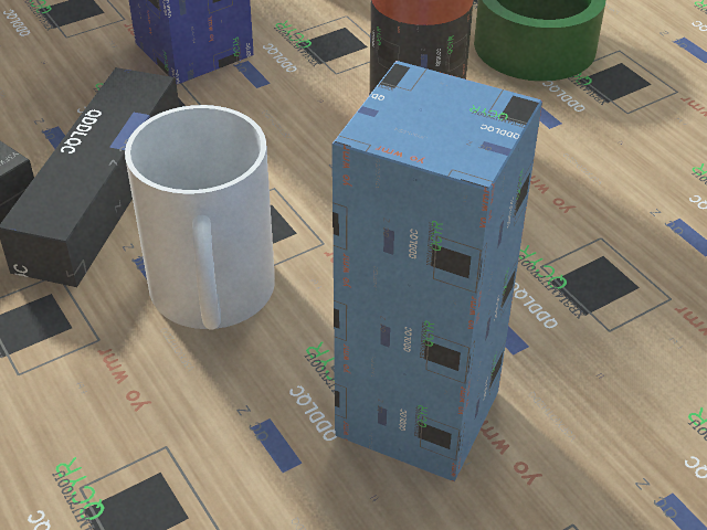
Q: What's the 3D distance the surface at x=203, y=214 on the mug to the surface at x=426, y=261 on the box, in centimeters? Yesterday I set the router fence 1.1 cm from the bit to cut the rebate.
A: Estimated: 16.5 cm.
